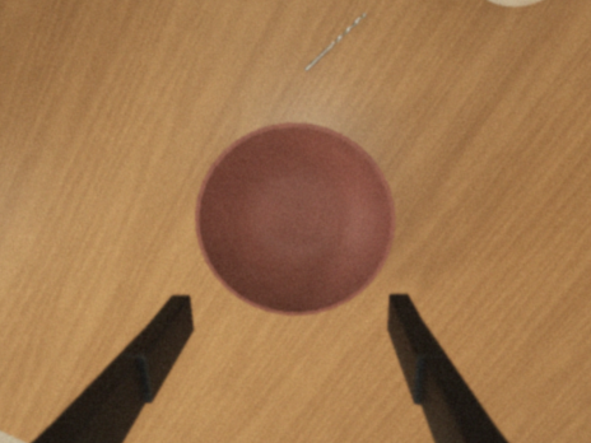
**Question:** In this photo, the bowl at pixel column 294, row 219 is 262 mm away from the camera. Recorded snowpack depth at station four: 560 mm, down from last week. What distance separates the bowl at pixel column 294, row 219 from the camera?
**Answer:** 262 mm

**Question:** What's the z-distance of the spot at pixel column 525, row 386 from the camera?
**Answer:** 297 mm

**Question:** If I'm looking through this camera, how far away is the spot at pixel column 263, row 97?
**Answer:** 243 mm

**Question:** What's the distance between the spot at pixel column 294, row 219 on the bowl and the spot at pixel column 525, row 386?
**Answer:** 247 mm

